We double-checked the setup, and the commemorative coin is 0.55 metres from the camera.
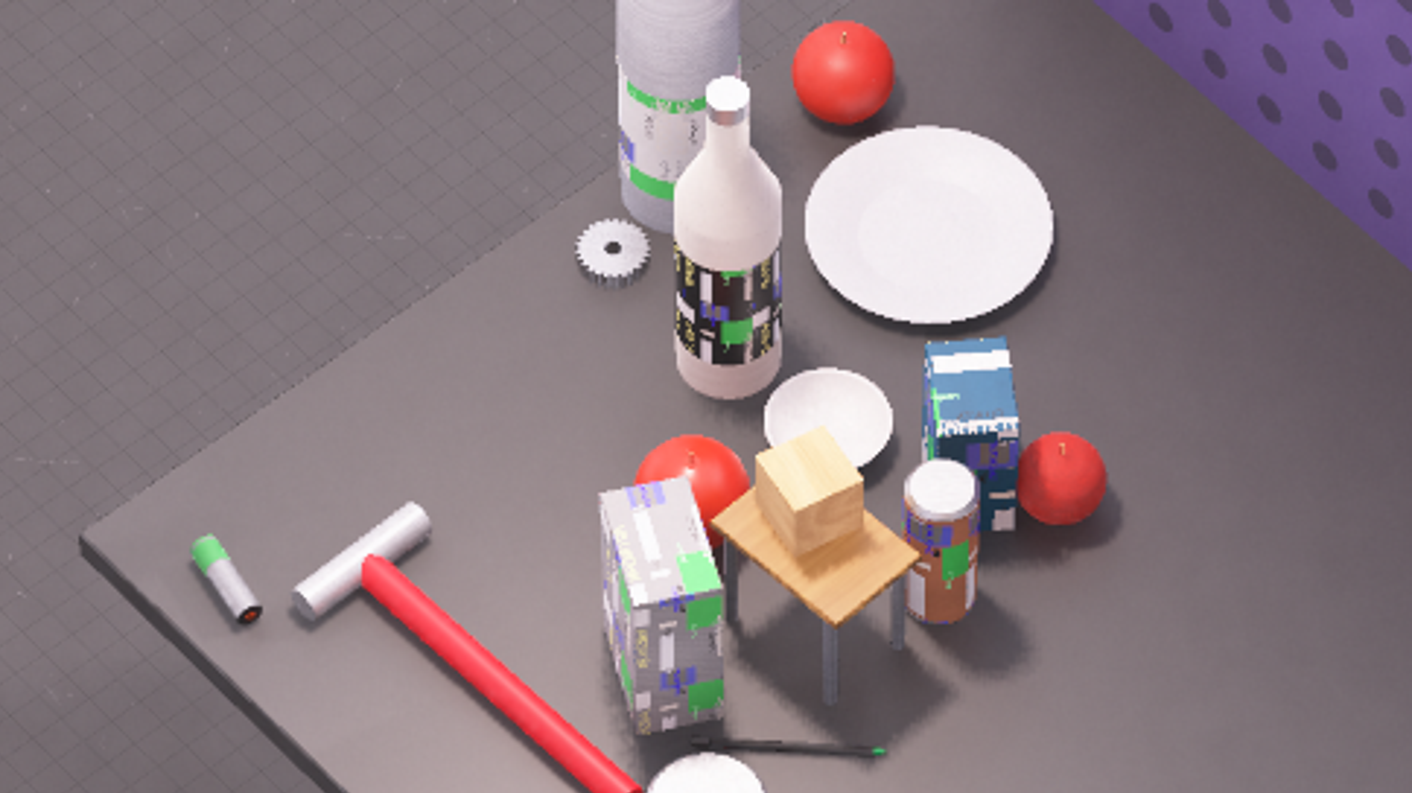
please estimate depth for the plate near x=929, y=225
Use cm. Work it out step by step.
Physical span ≈ 17.9 cm
Endpoints: (806, 225), (1051, 225)
Apparent span = 1051 − 806 = 245 px
Focal length ≈ 7130 px
Depth = focal length × physical span ÷ apparent span = 7130 × 17.9 ÷ 245 = 520.9 cm
